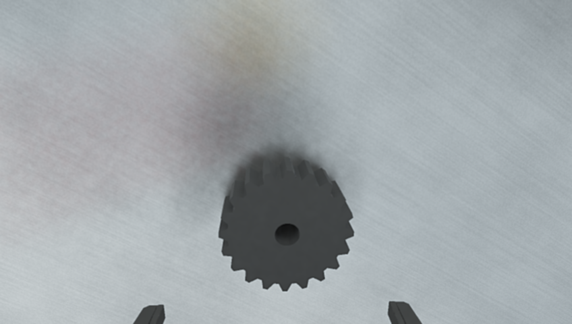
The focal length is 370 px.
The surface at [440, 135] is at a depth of 0.142 meters.
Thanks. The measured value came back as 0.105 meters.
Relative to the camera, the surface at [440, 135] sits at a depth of 0.105 meters.
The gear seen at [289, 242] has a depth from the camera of 0.101 meters.
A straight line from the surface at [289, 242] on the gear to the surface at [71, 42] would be 0.075 meters long.
